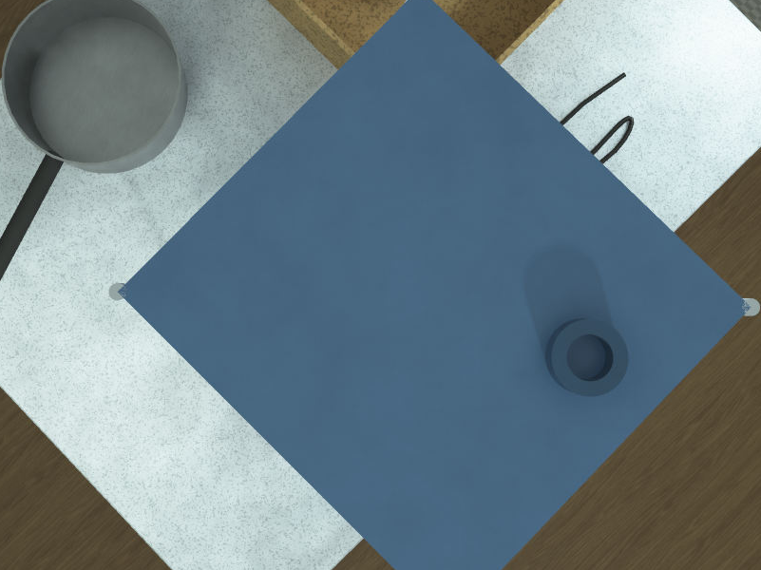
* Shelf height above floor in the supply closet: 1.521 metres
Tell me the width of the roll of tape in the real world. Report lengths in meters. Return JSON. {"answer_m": 0.057}
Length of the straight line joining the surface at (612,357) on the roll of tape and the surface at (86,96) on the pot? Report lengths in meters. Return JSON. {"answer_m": 0.79}
